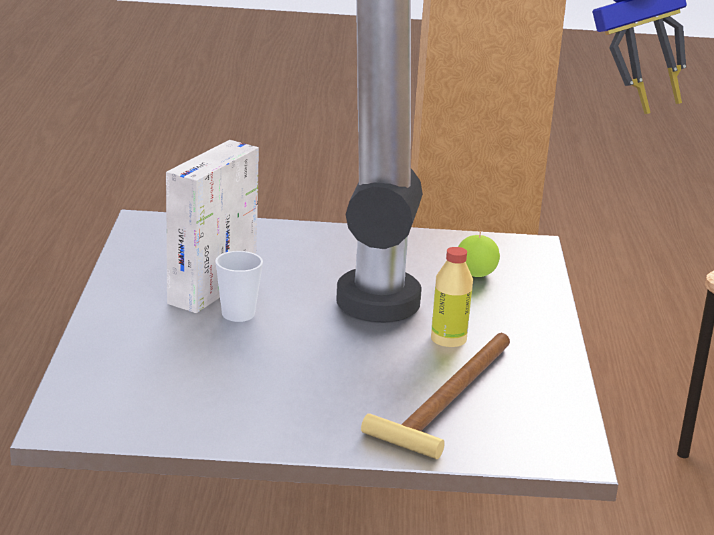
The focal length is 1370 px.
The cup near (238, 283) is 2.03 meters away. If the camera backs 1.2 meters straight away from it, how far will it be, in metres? 3.23
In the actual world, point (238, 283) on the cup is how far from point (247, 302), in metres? 0.04
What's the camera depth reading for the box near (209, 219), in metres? 2.04
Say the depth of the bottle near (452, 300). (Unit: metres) 2
